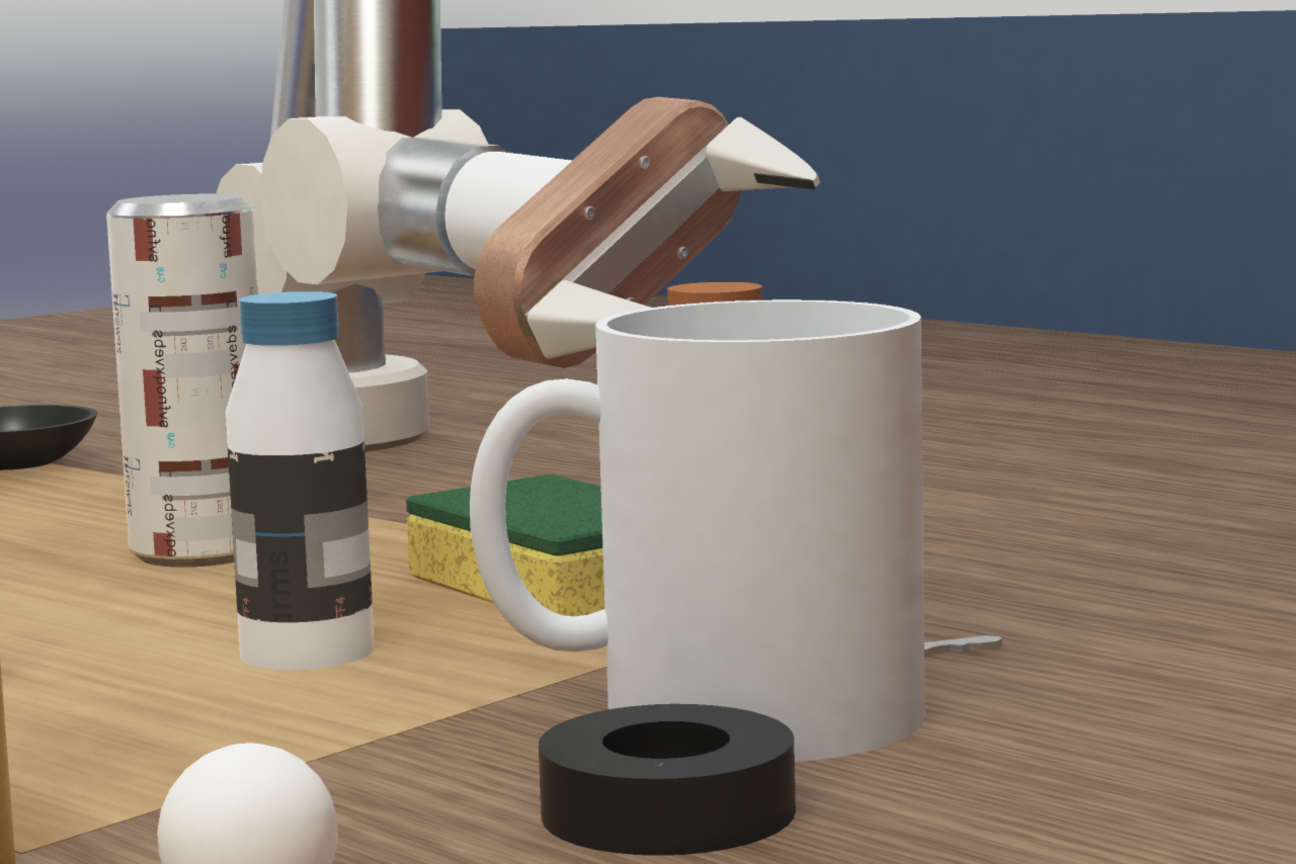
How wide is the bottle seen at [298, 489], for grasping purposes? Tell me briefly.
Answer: It's about 4.2 cm across.
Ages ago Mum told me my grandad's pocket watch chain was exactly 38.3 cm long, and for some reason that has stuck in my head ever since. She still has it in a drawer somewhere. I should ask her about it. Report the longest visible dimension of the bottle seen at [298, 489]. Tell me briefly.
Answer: My estimate is 11.6 cm.
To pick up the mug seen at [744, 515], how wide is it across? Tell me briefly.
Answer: Around 12.4 cm, I'd say.
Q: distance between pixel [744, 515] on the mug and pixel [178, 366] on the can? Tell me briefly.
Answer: It comes to 31.9 cm.
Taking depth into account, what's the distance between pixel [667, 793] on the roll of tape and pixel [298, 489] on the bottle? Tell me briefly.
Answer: About 21.4 cm apart.
